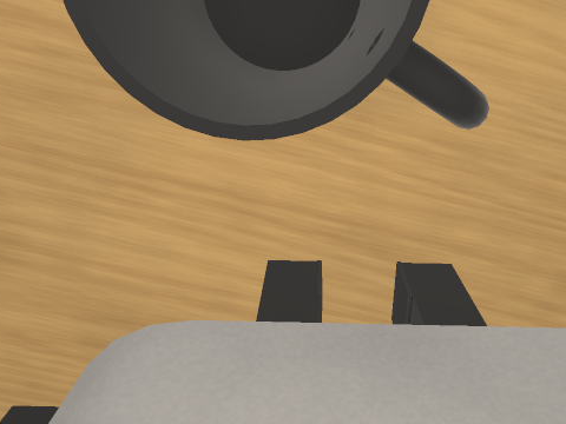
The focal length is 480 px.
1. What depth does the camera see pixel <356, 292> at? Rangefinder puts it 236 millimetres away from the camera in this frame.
From what you told me, 236 millimetres.
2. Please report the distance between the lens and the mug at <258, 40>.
192 millimetres.
